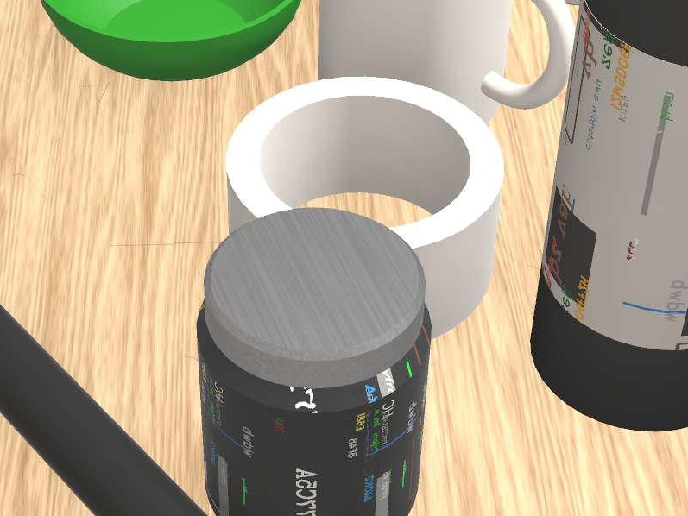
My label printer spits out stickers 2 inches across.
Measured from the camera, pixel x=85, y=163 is 25.1 inches away.
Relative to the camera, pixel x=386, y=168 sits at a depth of 24.3 inches.
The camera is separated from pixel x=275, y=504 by 18.5 inches.
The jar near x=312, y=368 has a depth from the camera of 17 inches.
